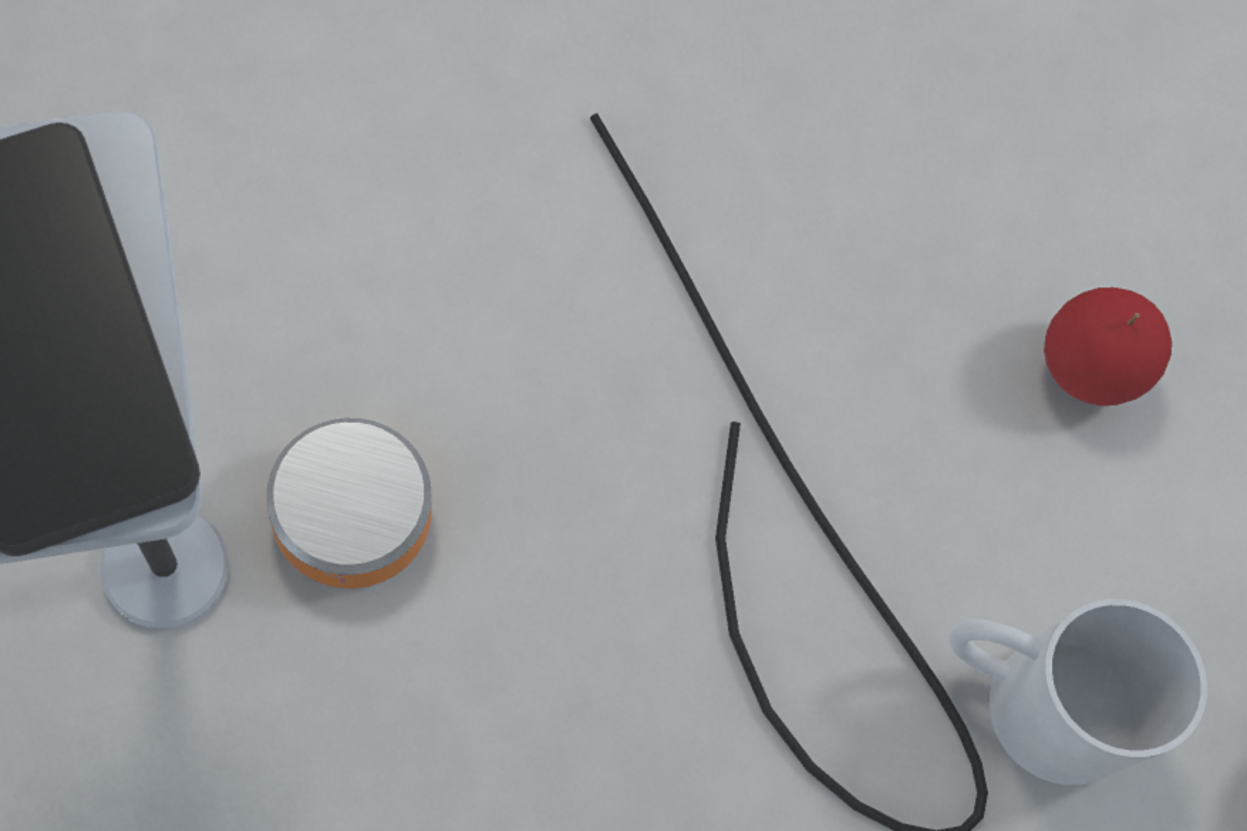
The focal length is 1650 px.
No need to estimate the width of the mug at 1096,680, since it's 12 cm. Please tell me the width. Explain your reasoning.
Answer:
Real size = 12.0 cm (as stated)
No estimate is needed, so the answer is 12.0 cm.
